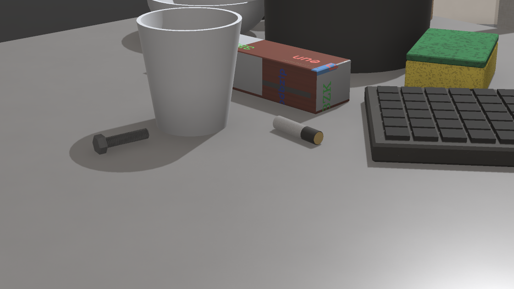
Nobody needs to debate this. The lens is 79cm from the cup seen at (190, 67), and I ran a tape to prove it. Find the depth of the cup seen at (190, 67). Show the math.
Depth = 79.0 cm (given)
No estimate is needed, so the answer is 79.0 cm.
